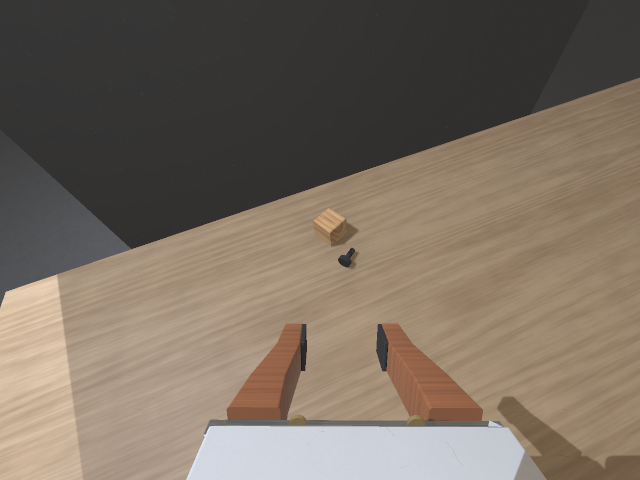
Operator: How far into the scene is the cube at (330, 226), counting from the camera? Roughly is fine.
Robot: approximately 42 cm
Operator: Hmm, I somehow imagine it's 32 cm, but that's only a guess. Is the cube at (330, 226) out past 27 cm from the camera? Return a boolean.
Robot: true
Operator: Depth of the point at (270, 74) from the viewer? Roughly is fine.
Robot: approximately 67 cm
